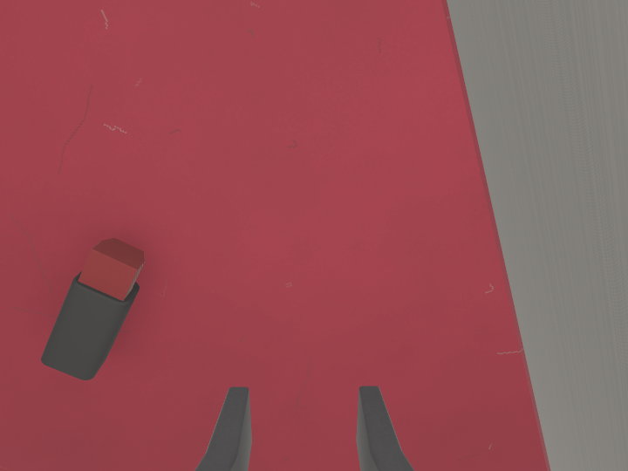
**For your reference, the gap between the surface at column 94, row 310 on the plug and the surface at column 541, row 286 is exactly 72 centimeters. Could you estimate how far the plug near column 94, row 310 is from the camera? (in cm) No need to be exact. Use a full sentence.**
Relative to the camera, the plug near column 94, row 310 sits at a depth of 17 centimeters.

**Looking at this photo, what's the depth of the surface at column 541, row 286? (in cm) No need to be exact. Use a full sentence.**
In camera coordinates, the surface at column 541, row 286 has a depth of 72 centimeters.

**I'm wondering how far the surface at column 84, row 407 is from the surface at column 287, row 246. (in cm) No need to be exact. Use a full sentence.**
Measured point to point, the surface at column 287, row 246 and the surface at column 84, row 407 are 13 centimeters apart.

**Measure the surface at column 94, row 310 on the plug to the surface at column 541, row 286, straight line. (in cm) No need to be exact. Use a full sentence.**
Measured in 3D, the distance from the surface at column 94, row 310 on the plug to the surface at column 541, row 286 is 72 centimeters.

